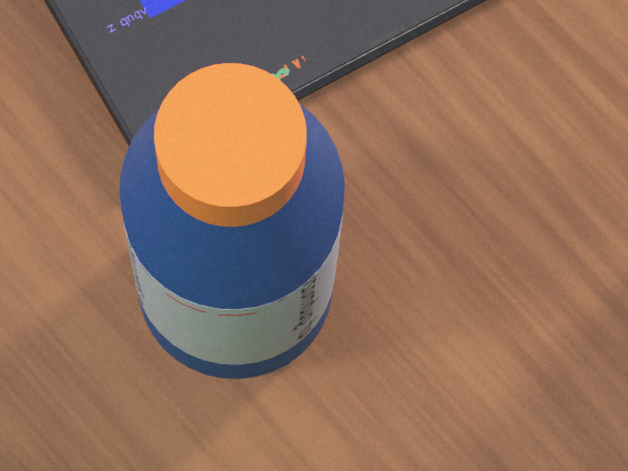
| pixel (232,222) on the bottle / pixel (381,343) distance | 10 centimeters |
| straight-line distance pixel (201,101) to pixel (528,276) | 13 centimeters |
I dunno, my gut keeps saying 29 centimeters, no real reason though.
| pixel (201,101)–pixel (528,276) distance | 13 centimeters |
